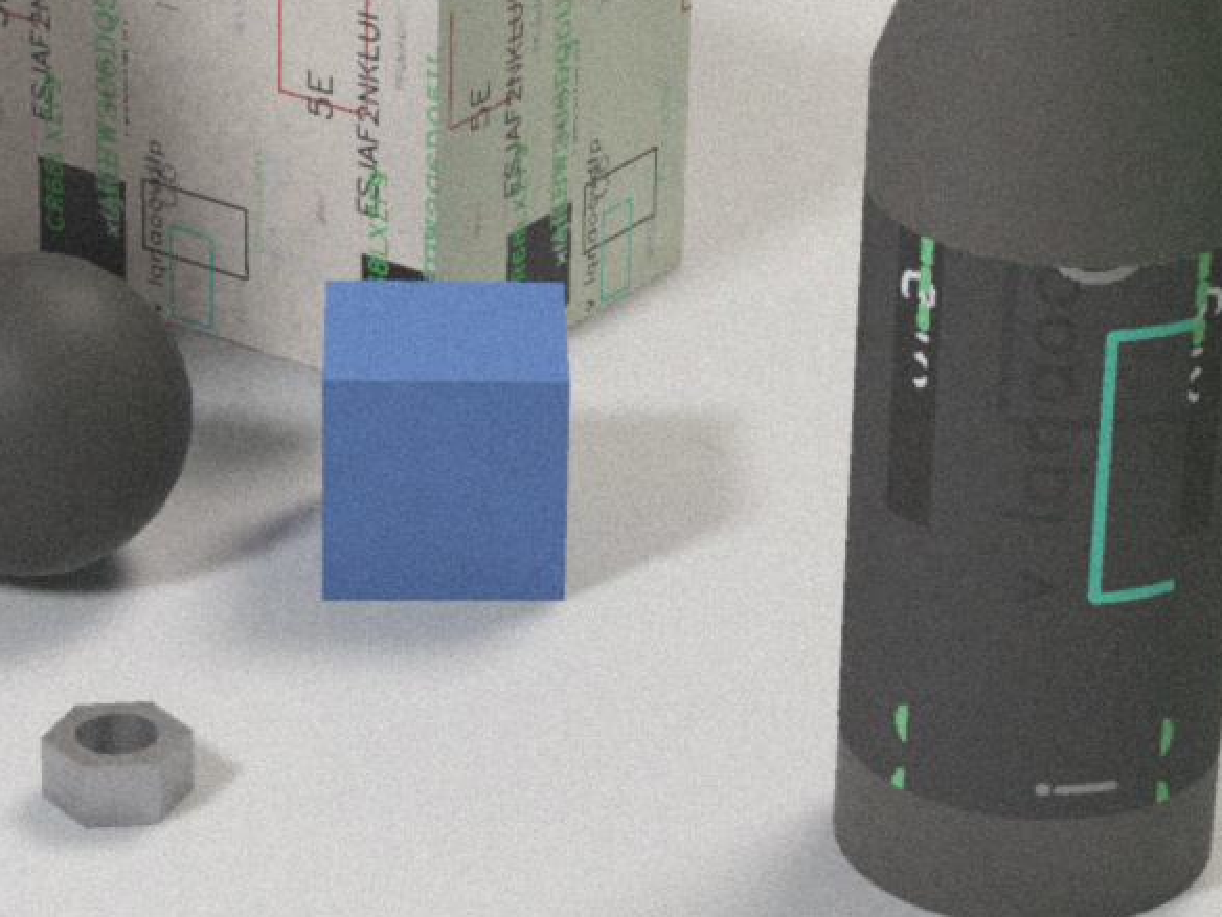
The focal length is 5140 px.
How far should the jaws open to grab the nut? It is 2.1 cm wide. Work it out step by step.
Actual size = 2.1 cm, as given
There's nothing to calculate: the width is 2.1 cm.
